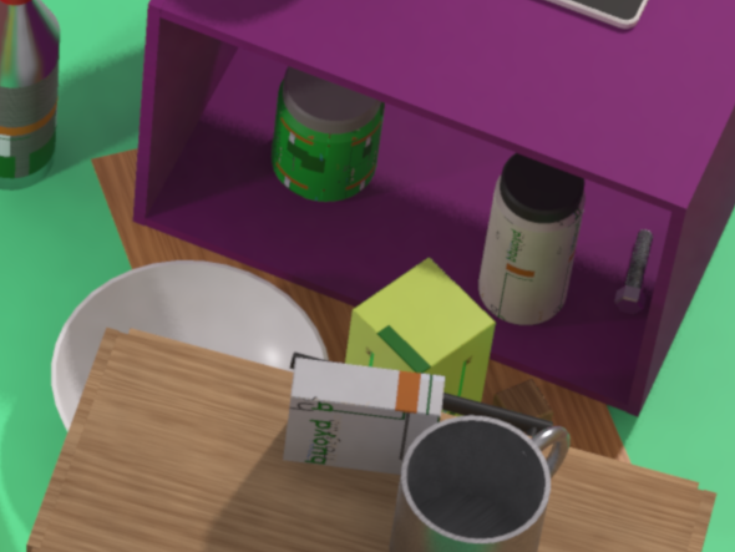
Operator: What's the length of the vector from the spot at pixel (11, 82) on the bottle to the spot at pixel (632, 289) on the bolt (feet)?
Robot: 1.5ft
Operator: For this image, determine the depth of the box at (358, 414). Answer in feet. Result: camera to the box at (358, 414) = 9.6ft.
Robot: 9.6ft
